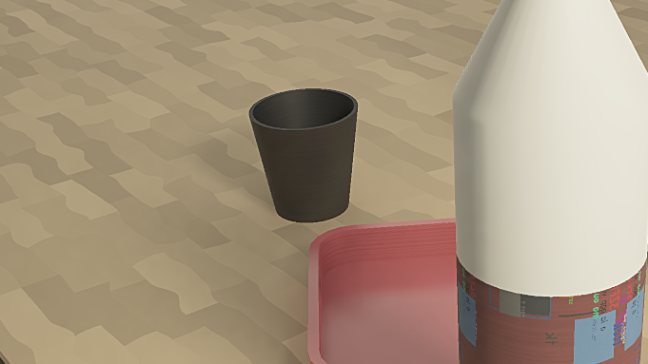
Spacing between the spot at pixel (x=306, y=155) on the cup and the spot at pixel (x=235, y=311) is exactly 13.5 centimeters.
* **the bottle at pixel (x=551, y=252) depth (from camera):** 46.6 centimeters
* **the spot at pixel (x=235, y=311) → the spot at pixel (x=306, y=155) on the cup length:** 13.5 centimeters
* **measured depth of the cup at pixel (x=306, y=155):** 83.7 centimeters
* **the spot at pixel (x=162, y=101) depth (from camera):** 112.2 centimeters
